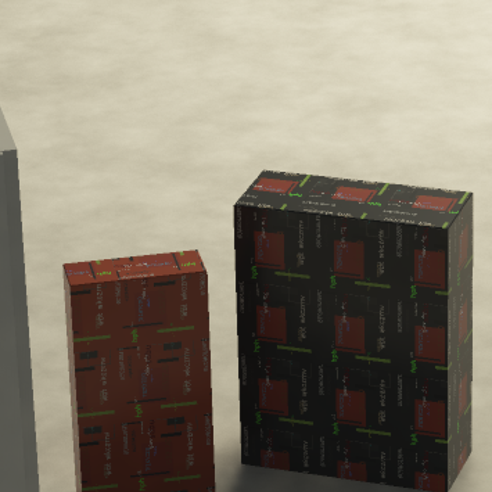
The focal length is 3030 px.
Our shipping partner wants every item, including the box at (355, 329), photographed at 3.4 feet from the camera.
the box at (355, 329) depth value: 7.1 feet
